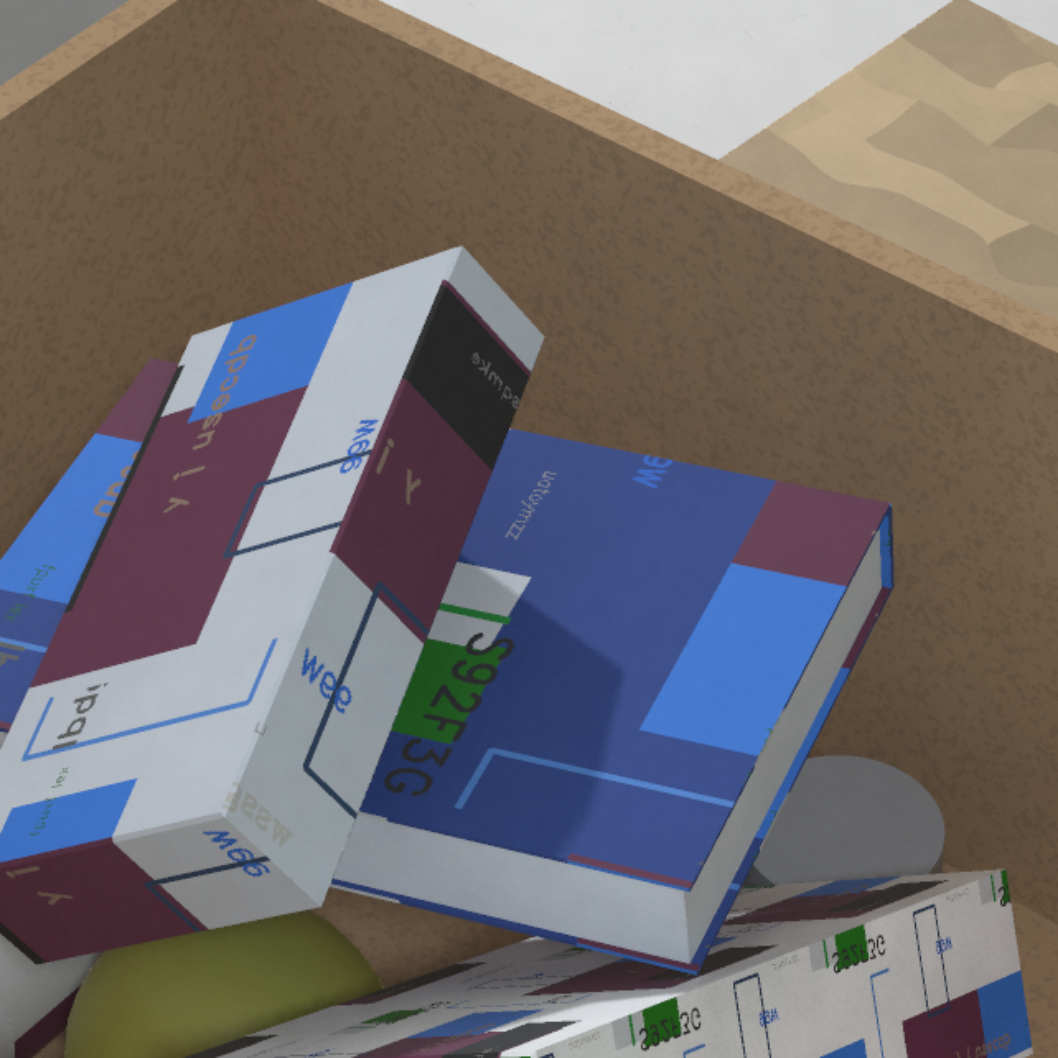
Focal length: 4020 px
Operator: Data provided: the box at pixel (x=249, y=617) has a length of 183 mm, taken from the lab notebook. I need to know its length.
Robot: The stated value is 183 mm.
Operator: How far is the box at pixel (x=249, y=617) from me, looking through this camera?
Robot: The camera is 910 mm from the box at pixel (x=249, y=617).
